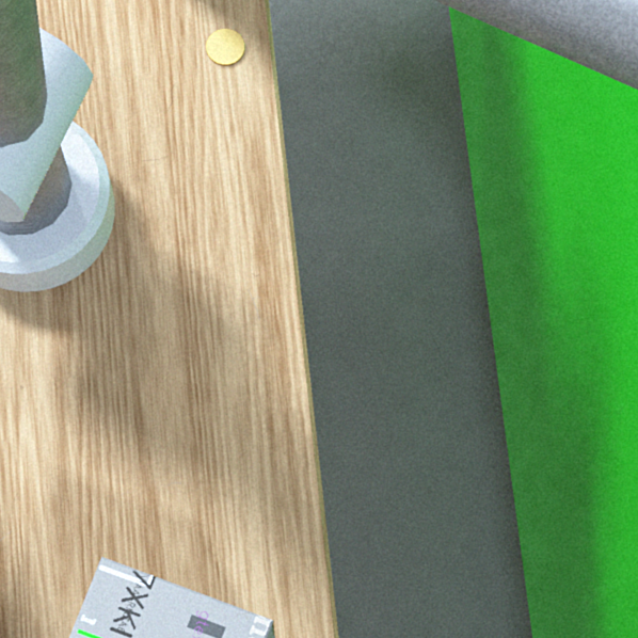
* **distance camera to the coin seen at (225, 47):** 95.2 centimeters.
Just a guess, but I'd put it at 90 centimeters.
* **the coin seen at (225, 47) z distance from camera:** 95.2 centimeters.
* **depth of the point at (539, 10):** 49.7 centimeters.
